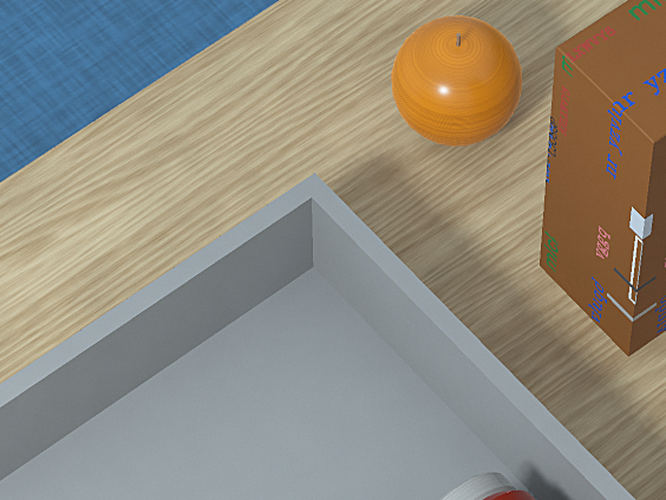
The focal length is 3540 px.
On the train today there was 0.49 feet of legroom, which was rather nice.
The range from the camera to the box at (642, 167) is 6.1 feet.
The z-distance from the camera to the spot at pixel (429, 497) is 6.5 feet.
